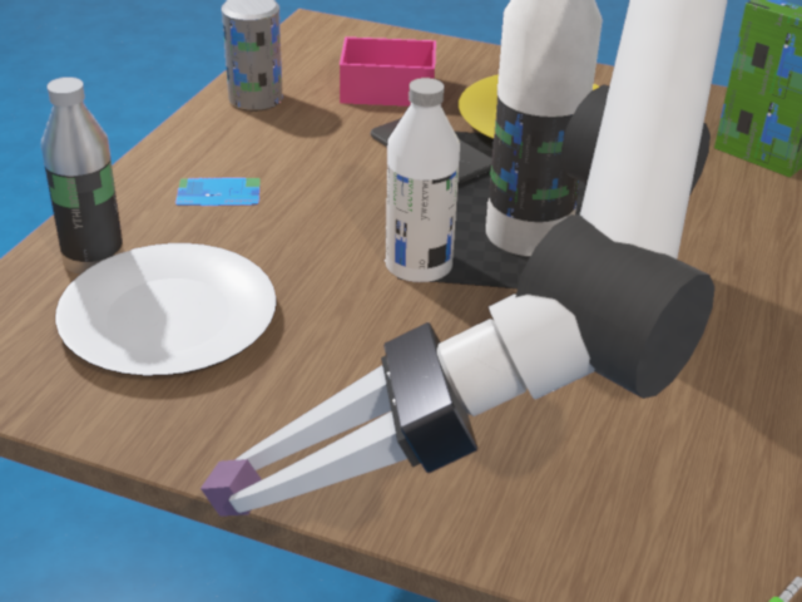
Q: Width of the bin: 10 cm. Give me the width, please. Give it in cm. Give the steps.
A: True span ≈ 10.0 cm (from the question)
There's nothing to calculate: the width is 10.0 cm.
